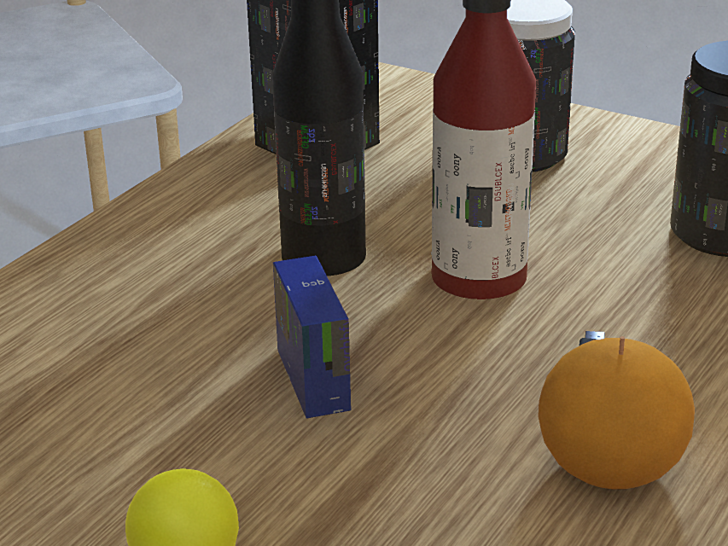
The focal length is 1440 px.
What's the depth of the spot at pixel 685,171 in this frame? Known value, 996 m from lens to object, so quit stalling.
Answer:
It looks closer to 996 millimetres, so I'd double-check that 996 m.
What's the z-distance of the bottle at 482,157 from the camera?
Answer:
912 millimetres
